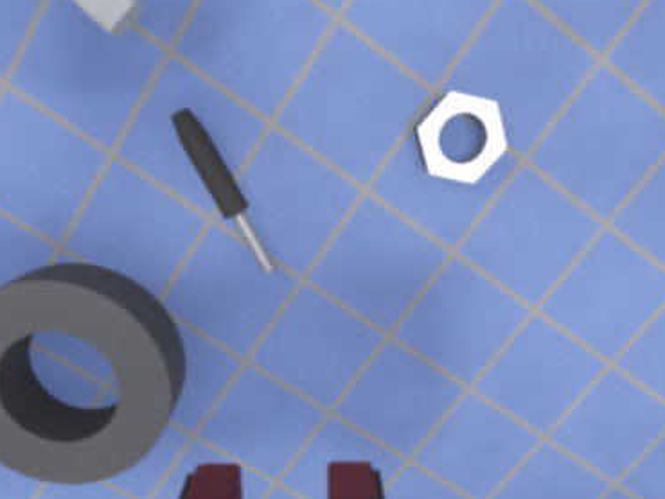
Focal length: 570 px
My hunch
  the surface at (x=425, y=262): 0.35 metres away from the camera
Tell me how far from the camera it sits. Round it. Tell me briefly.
I'd say 0.16 metres.
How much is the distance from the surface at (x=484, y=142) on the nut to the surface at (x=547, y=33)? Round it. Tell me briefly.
Close to 0.03 metres.
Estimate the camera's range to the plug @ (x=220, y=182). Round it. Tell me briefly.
I'd estimate 0.15 metres.
